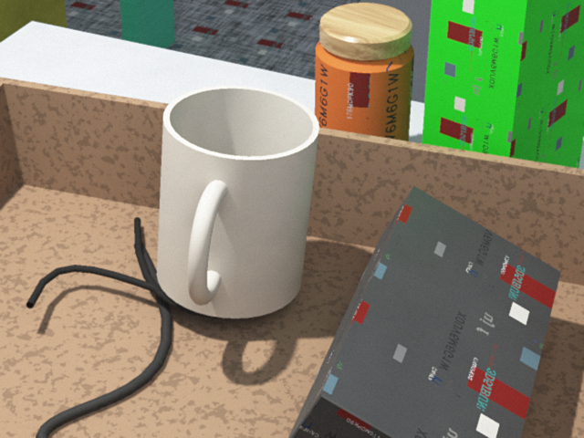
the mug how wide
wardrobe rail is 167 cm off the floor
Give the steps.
Depth ~ 69.0 cm
Edge pixels: (160, 193), (310, 210)
Apparent size = sqrt((310 - 160)**2 + (210 - 193)**2) = 151 px
Focal length ~ 1310 px
Physical size = depth * apparent size / focal length = 69.0 * 151 / 1310 = 8.0 cm
